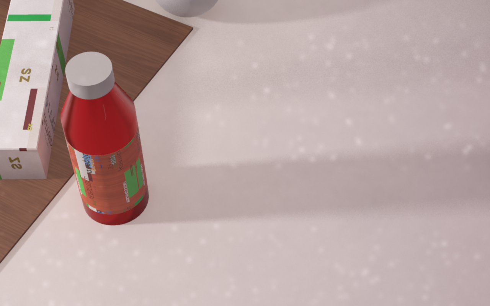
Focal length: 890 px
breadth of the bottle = 5 cm
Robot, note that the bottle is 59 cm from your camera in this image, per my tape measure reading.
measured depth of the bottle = 59 cm
